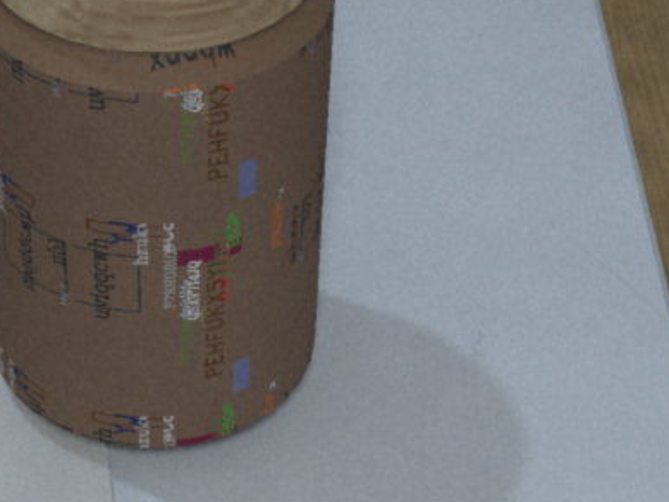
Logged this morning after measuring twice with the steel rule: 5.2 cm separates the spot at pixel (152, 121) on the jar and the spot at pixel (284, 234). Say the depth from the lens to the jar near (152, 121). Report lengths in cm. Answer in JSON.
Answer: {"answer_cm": 46.2}
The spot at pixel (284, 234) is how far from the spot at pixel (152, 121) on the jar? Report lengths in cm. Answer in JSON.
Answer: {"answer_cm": 5.2}
